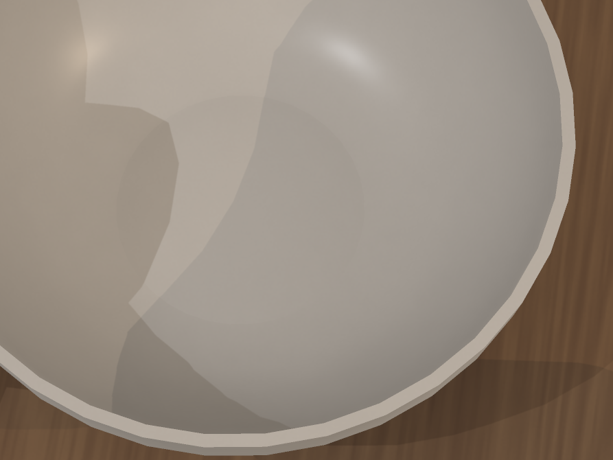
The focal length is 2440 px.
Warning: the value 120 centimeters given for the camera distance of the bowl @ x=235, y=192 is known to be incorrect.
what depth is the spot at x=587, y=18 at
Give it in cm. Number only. 62.9
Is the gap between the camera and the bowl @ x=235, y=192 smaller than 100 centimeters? yes
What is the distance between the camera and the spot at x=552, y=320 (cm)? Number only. 59.8
